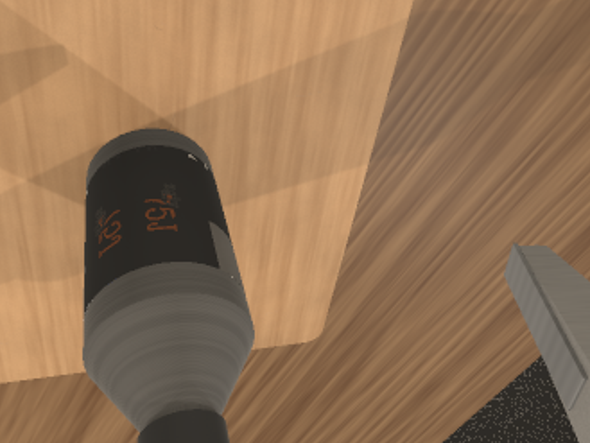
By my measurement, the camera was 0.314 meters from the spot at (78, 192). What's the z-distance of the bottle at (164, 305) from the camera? It's 0.215 meters away.
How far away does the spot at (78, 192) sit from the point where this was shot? It's 0.314 meters away.
